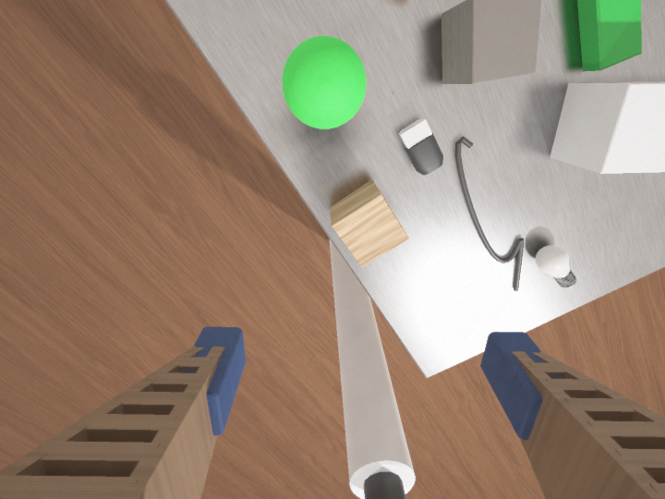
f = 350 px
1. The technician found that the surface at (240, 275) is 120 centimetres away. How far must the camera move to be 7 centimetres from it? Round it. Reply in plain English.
That comes to 113 centimetres.
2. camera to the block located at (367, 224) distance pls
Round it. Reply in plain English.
The depth at the block located at (367, 224) is 26 centimetres.
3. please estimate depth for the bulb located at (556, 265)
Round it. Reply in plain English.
The range from the camera to the bulb located at (556, 265) is 30 centimetres.
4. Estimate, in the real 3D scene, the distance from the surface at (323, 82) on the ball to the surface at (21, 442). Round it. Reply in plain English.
The 3D distance between the surface at (323, 82) on the ball and the surface at (21, 442) comes to 208 centimetres.
